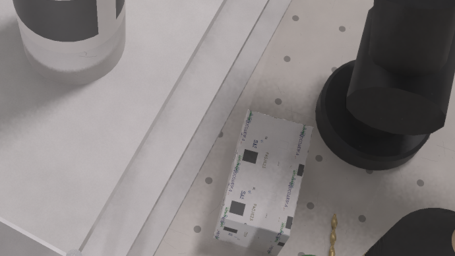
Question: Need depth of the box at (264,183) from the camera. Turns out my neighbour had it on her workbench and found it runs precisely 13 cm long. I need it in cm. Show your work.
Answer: Physical size = 13.0 cm (from the question)
Opposite edges: (248, 247), (281, 118)
Apparent size = √((281 − 248)² + (247 − 118)²) = 133 px
Focal length ≈ 850 px
Depth = focal length × physical size / apparent size = 850 × 13.0 / 133 = 83.1 cm
